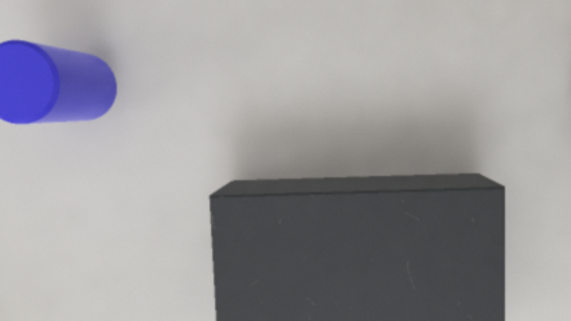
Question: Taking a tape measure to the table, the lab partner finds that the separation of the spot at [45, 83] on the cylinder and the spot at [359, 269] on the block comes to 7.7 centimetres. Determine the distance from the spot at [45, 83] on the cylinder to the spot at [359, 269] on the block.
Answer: 7.7 centimetres

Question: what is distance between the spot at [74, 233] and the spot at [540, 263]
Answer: 12.5 centimetres

